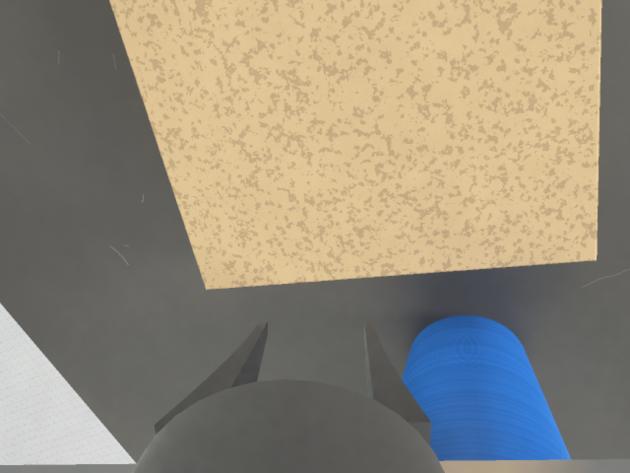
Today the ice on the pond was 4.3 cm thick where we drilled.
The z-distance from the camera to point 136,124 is 20.9 cm.
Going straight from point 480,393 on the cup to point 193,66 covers 13.7 cm.
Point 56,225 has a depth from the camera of 23.9 cm.
